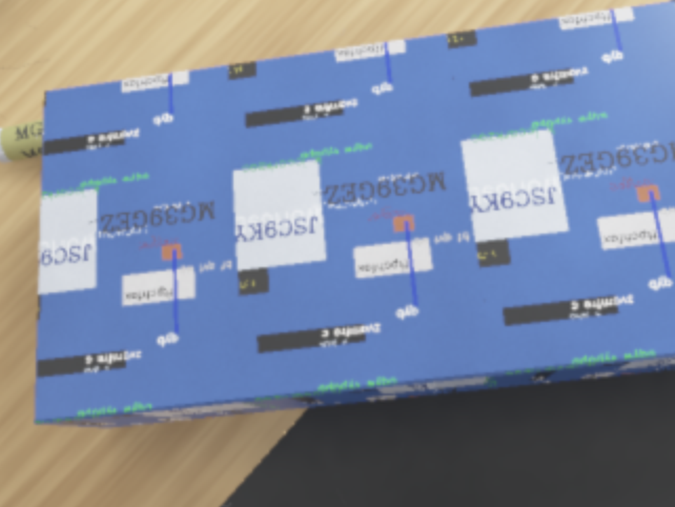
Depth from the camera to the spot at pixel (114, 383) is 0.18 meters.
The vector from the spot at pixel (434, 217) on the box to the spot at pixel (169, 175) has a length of 0.07 meters.
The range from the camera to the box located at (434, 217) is 0.18 meters.
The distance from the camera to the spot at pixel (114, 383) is 0.18 meters.
